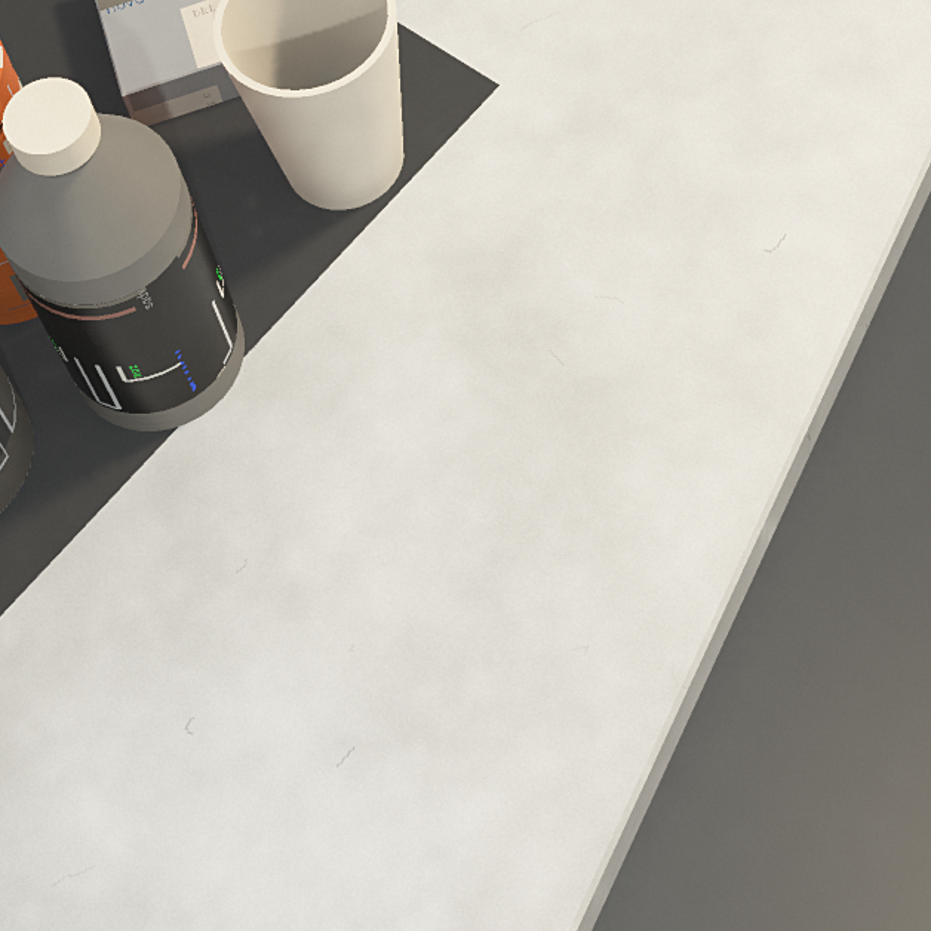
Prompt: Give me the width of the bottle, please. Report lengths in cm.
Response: Around 6.4 cm across.

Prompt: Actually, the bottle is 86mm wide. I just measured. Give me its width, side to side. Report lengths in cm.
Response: 8.6 cm wide.

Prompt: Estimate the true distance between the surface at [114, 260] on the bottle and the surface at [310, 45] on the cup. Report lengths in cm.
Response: I get 21.7 cm.

